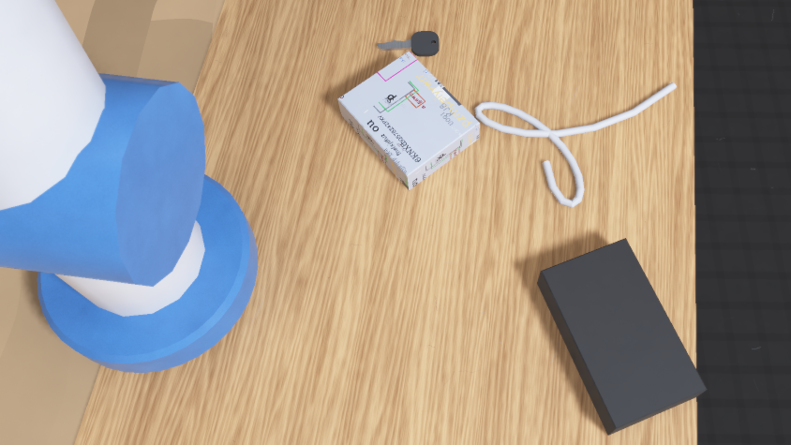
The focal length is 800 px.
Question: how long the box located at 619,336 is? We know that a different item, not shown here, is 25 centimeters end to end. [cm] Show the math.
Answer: Depth ≈ 52.0 cm
Endpoints: (583, 254), (658, 414)
Span in pixels = √((658 - 583)² + (414 - 254)²) = 177 px
Real span = depth × span in pixels / focal length = 52.0 × 177 / 800 = 11.5 cm
